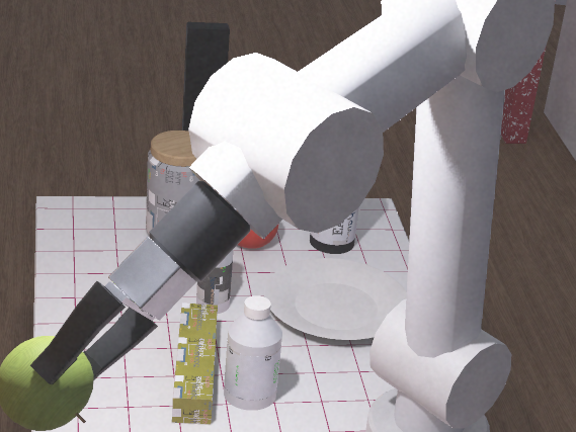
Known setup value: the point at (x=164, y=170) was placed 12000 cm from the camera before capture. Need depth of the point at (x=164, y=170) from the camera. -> It looks closer to 180.1 cm, so I'd double-check that 12000 cm.
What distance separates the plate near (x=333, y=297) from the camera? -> 177.7 cm
